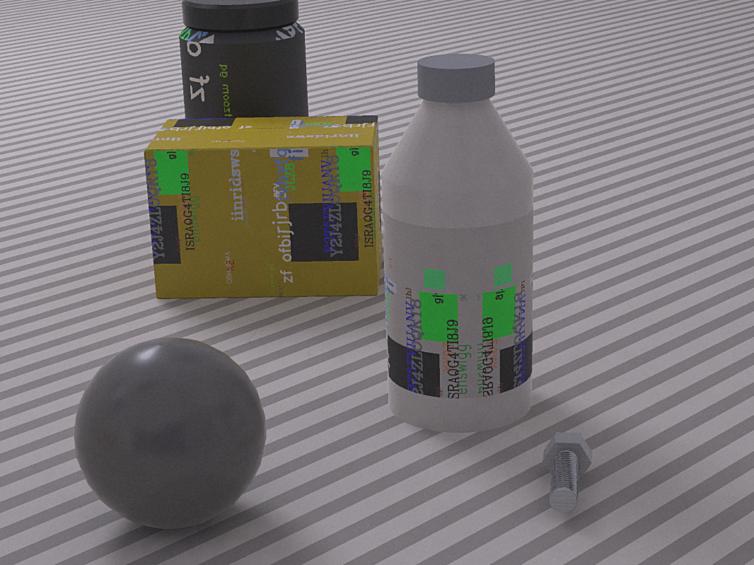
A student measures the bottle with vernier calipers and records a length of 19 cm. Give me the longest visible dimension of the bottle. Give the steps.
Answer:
Actual size: about 19.0 cm (your figure)
There's nothing to calculate: the length is 19.0 cm.
